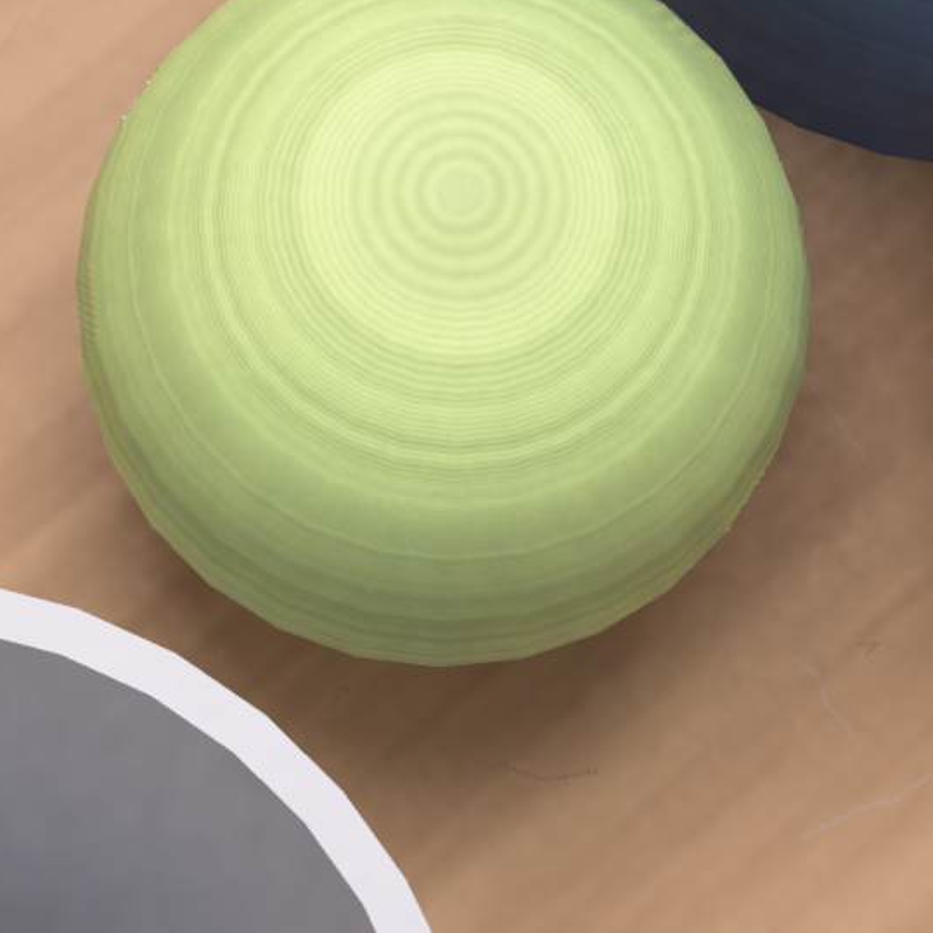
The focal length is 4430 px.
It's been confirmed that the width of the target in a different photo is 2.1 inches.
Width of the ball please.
2.1 inches
